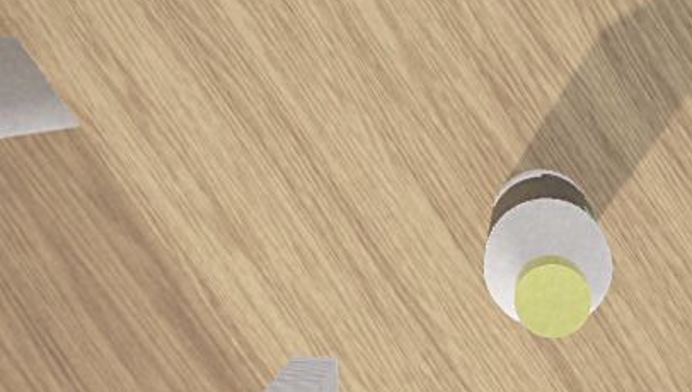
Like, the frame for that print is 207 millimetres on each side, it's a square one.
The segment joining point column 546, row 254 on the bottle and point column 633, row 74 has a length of 156 millimetres.
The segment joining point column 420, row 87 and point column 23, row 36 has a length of 246 millimetres.
